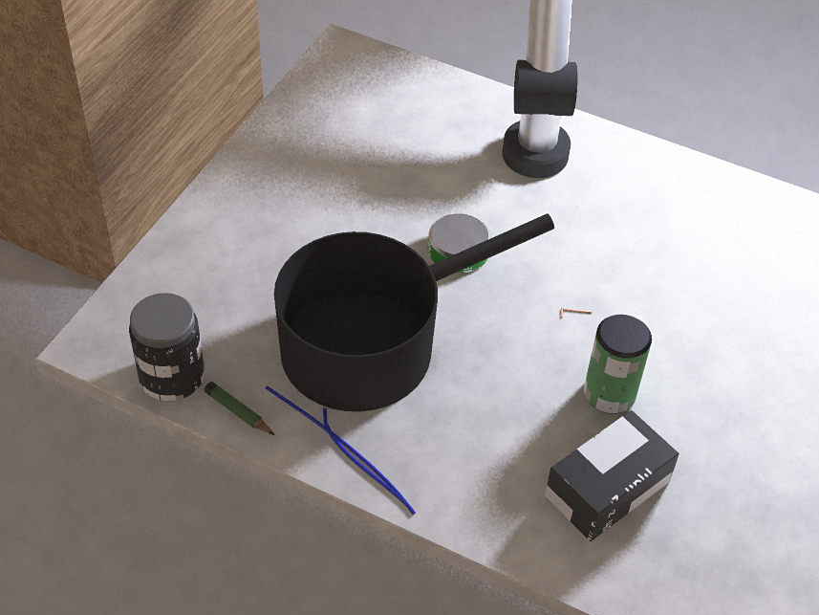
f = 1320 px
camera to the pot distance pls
~5.7 ft
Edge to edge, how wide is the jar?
~0.3 ft
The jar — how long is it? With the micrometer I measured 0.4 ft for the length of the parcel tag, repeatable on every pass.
~0.4 ft
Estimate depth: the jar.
~5.1 ft
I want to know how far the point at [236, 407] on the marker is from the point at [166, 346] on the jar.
~0.4 ft
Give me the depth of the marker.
~5.3 ft
